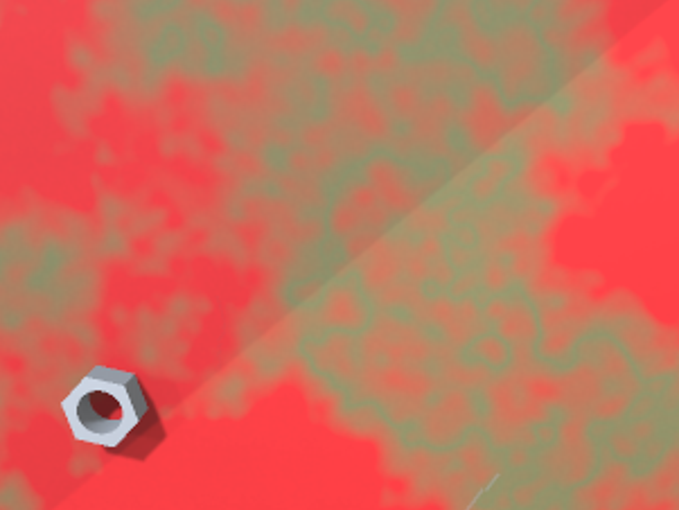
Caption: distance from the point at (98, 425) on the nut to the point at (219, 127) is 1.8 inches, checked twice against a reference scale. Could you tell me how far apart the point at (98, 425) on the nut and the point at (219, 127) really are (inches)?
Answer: From what you told me, 1.8 inches.
